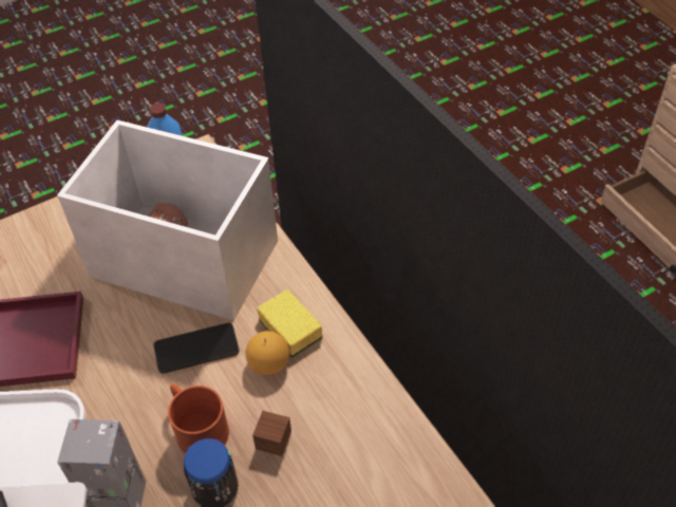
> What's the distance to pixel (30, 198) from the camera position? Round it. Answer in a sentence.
The range from the camera to pixel (30, 198) is 299 centimetres.
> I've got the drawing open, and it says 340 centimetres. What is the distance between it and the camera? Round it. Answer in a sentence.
The depth at pixel (30, 198) is 340 centimetres.
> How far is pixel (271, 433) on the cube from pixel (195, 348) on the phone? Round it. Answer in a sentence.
A straight line from pixel (271, 433) on the cube to pixel (195, 348) on the phone would be 27 centimetres long.
